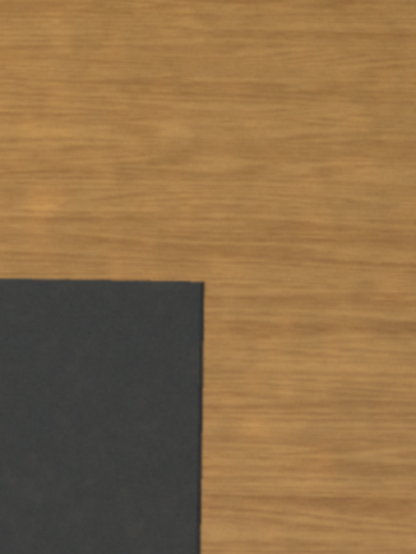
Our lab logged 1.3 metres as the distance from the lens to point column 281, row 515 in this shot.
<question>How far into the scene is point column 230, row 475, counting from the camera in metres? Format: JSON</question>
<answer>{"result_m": 1.3}</answer>
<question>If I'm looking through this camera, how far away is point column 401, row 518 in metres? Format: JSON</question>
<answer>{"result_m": 1.3}</answer>
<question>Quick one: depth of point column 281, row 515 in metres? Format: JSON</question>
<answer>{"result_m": 1.3}</answer>
